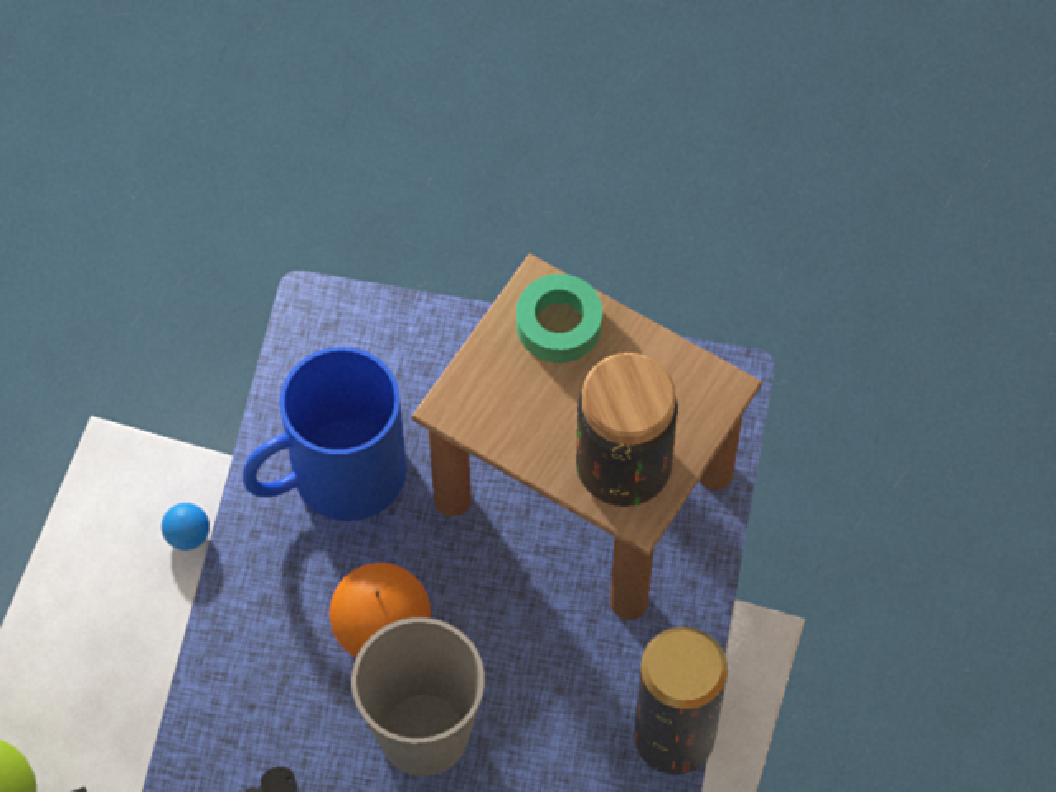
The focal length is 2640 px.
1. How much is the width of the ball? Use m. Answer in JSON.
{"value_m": 0.03}
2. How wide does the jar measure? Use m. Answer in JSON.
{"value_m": 0.06}
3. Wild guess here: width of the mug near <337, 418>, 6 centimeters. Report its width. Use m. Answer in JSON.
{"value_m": 0.08}
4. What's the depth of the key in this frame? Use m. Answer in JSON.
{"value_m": 1.71}
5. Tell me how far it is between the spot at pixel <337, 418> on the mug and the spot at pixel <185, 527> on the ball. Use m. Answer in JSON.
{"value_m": 0.14}
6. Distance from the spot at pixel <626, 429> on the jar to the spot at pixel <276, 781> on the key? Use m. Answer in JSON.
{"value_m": 0.35}
